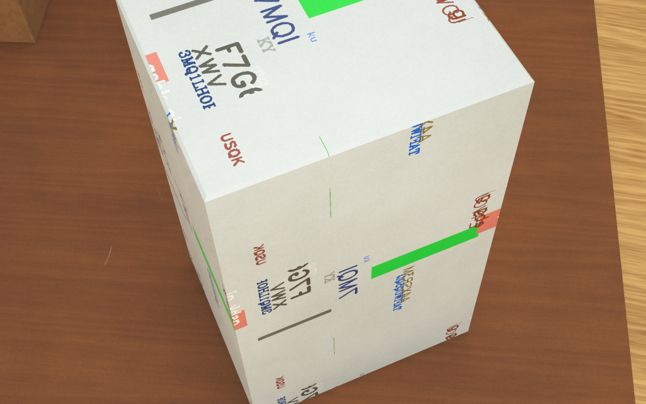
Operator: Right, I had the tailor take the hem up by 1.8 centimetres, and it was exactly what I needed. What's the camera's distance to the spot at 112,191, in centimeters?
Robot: 34.6
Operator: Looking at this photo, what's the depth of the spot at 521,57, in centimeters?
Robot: 37.8
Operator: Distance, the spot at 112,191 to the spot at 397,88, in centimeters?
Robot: 17.6
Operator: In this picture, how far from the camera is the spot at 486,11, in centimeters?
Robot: 39.3
